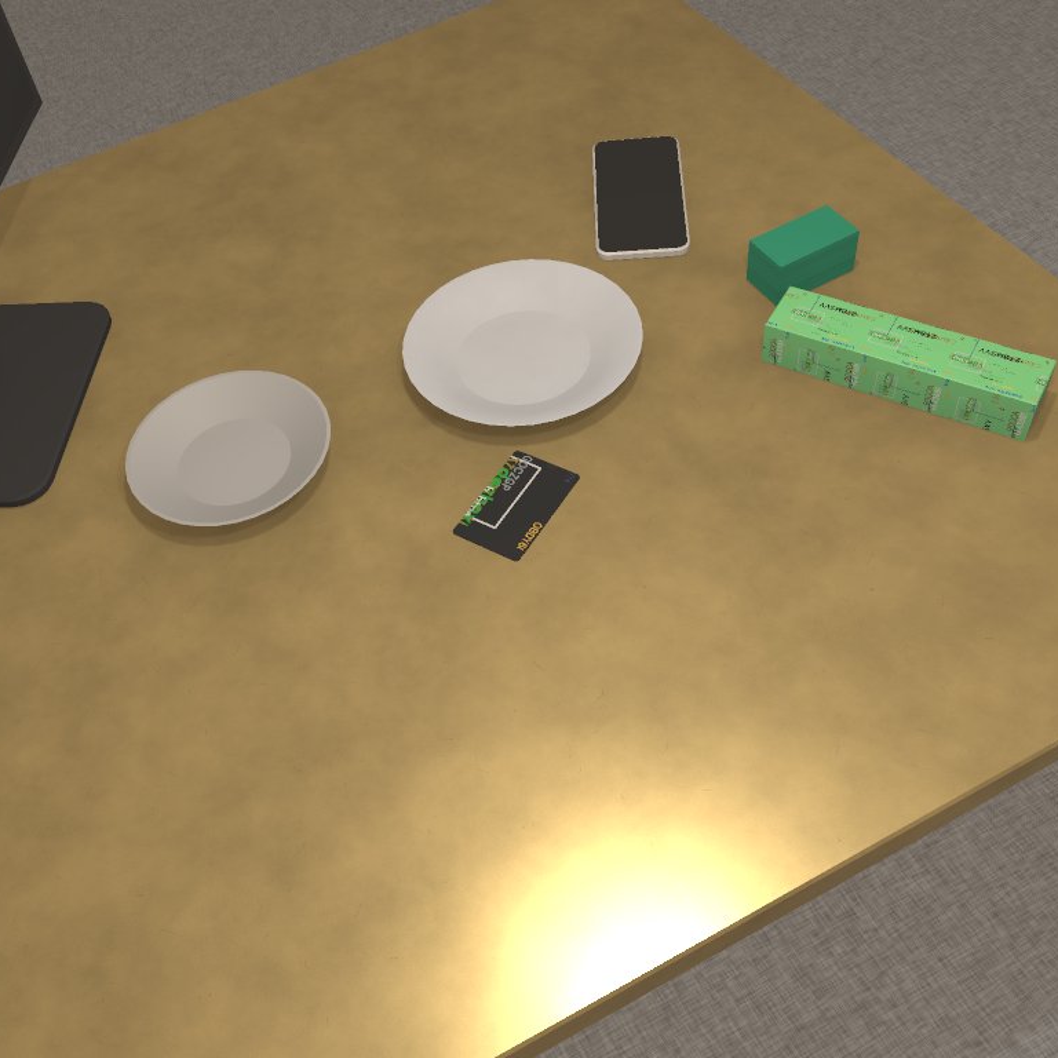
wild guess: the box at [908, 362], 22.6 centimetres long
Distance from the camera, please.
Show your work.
Actual size ≈ 18.9 cm
Edge pixels: (769, 319), (1042, 401)
Size in the image = √((1042 - 769)² + (401 - 319)²) = 285 px
Focal length ≈ 1240 px
Depth = focal length · actual size / size in the image = 1240 · 18.9 / 285 = 82.2 cm
